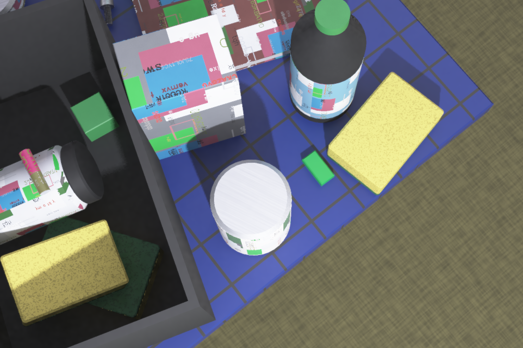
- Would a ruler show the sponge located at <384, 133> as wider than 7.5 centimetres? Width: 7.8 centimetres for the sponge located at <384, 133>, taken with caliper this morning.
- yes
